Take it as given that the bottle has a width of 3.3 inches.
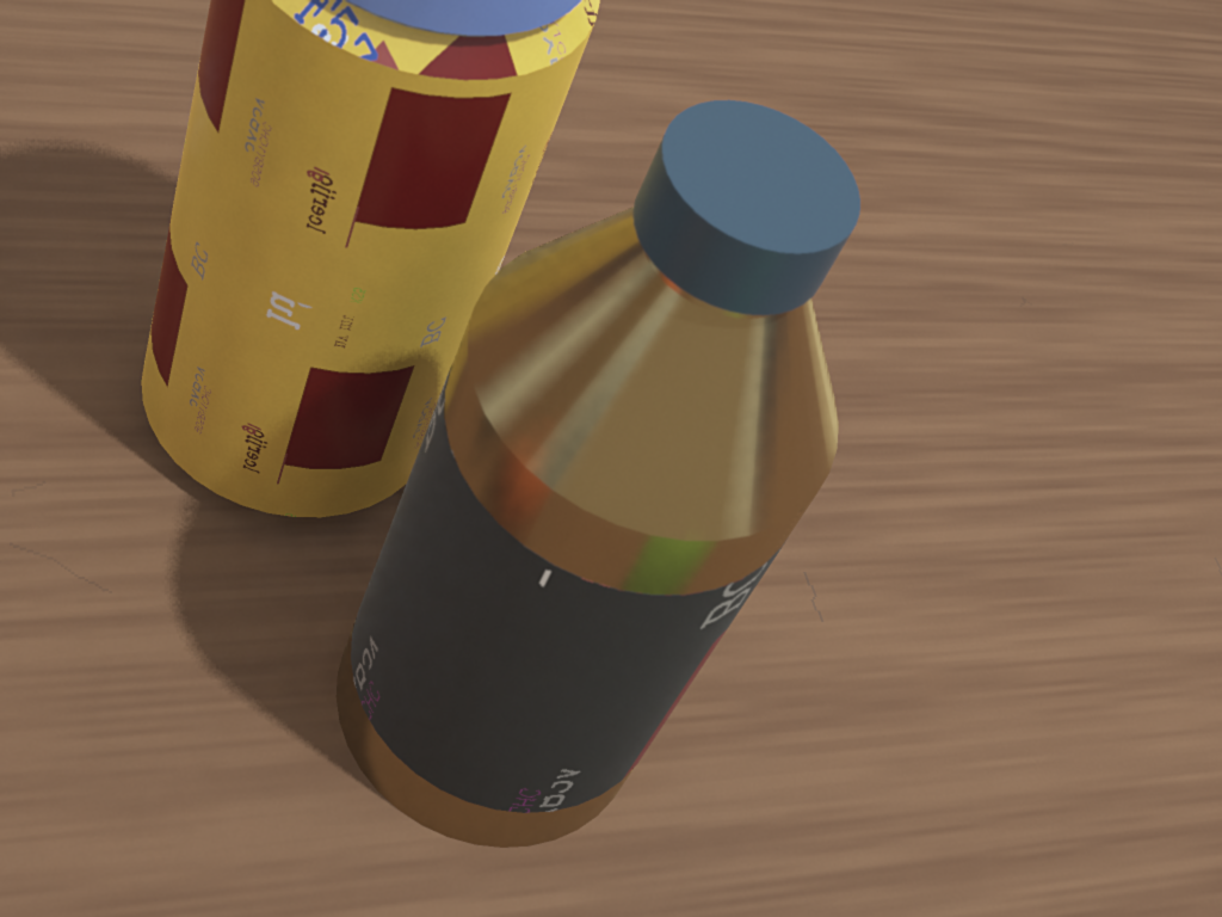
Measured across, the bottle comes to 3.3 inches.
